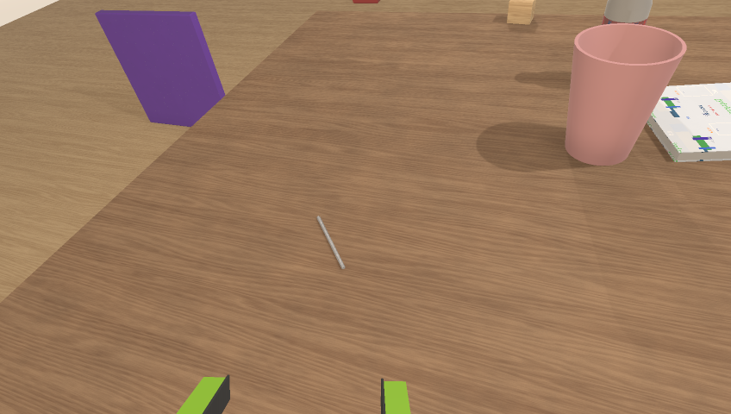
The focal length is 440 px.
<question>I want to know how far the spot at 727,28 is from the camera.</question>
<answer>625 millimetres.</answer>
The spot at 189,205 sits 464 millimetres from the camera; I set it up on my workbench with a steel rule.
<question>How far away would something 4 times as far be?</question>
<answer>1856 millimetres.</answer>
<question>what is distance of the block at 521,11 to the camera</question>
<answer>698 millimetres.</answer>
